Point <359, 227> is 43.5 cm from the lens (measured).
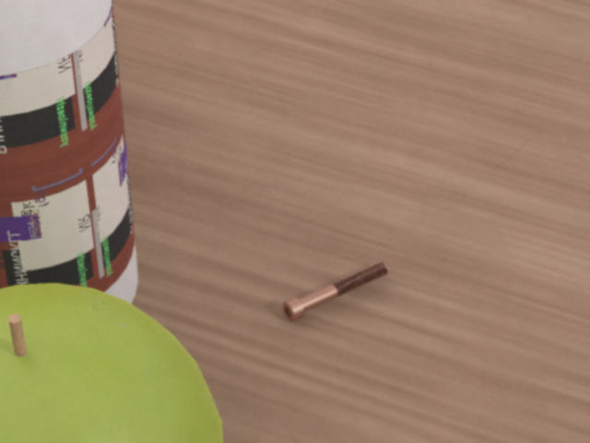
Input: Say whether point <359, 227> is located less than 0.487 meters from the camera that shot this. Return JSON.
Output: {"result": true}
